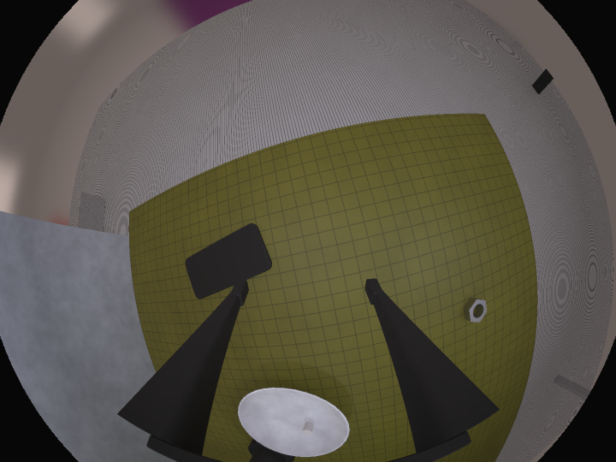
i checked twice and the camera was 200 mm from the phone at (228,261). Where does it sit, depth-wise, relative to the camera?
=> 200 mm.
